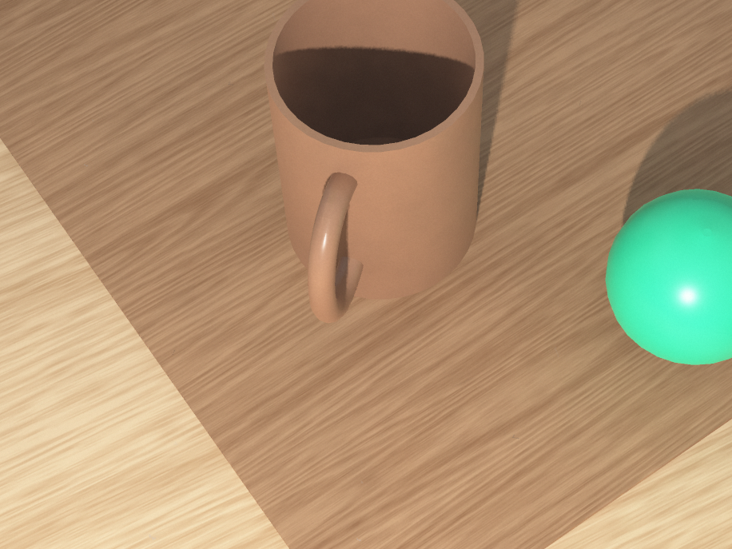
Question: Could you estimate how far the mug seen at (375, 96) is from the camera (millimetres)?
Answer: 675 millimetres

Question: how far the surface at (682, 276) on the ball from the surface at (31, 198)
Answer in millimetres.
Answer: 277 millimetres

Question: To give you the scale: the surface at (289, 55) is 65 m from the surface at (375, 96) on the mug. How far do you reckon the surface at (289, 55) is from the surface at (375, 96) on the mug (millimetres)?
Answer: That 65 m doesn't fit this picture. I'd estimate 65 millimetres.

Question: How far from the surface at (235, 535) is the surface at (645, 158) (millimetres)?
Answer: 233 millimetres

